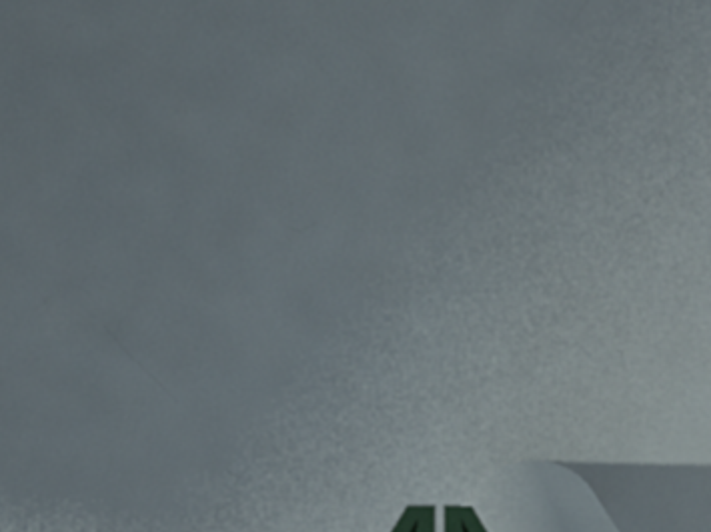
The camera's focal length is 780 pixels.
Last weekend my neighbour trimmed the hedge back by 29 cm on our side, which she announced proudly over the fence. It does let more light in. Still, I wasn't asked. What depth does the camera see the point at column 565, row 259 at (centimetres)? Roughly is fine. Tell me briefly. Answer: Close to 25 cm.
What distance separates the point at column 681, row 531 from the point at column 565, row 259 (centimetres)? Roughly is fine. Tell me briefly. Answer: Close to 11 cm.
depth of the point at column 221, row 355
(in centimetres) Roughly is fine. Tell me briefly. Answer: I'd say 27 cm.
